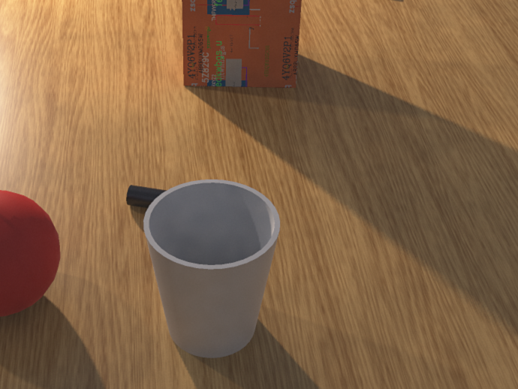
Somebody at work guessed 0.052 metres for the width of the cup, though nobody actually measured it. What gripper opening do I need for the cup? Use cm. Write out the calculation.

Distance from the camera: about 47.8 cm
Opposite edges: (149, 252), (266, 281)
Span in pixels = sqrt((266 - 149)^2 + (281 - 252)^2) = 121 px
Focal length: about 890 px
True span = distance from the camera * span in pixels / focal length = 47.8 * 121 / 890 = 6.5 cm
